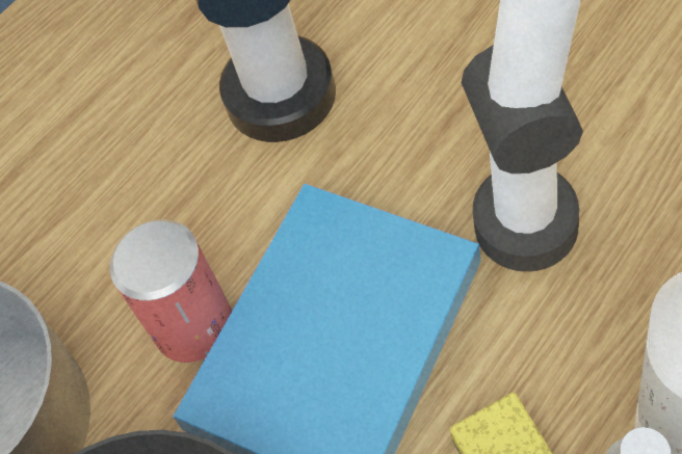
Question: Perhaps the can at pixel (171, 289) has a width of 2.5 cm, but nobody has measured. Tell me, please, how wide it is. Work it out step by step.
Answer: Depth ≈ 84.6 cm
Edges: (135, 315), (209, 266)
Span in pixels = √((209 − 135)² + (315 − 266)²) = 89 px
Focal length ≈ 1150 px
True span = depth × span in pixels / focal length = 84.6 × 89 / 1150 = 6.5 cm
